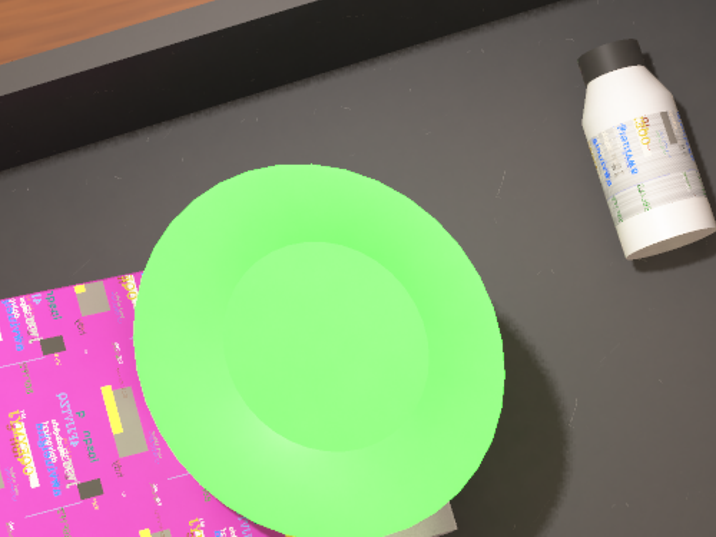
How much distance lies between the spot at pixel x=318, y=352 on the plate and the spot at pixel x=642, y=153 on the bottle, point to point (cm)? 17.5
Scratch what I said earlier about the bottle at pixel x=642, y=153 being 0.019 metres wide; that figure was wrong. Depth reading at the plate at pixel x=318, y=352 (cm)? 82.3
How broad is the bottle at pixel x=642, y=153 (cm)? 4.3
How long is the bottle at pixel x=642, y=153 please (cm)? 9.9
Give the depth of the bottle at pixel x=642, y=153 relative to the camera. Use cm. 89.4
